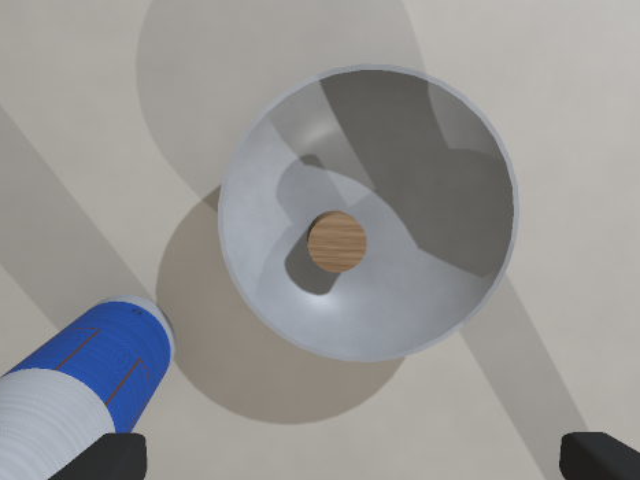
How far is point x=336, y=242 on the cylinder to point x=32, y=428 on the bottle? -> 17.9 centimetres
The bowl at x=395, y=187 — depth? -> 30.7 centimetres
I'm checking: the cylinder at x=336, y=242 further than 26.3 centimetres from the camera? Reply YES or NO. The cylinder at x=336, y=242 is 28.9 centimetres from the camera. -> YES
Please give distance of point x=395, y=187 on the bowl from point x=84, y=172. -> 20 centimetres
